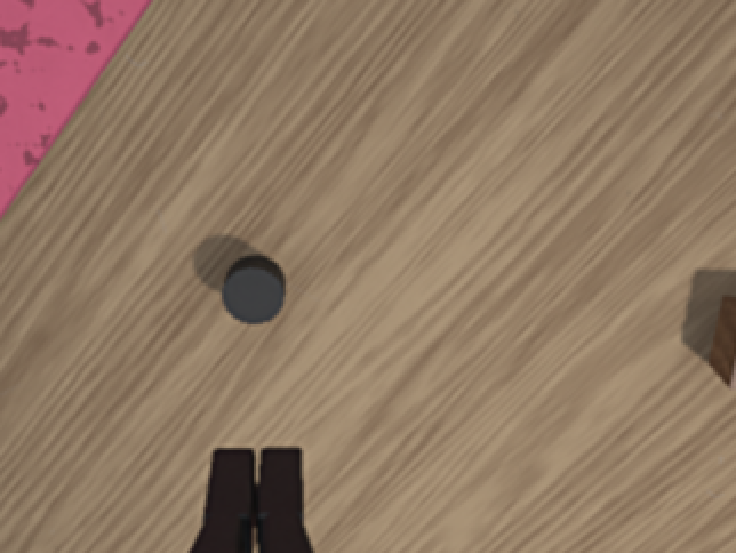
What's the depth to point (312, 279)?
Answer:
31.3 centimetres
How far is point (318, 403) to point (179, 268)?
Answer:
8.5 centimetres
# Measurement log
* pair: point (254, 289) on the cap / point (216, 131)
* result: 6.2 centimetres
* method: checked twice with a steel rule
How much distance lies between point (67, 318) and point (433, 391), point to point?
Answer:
15.5 centimetres
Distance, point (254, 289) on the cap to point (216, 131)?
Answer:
6.2 centimetres
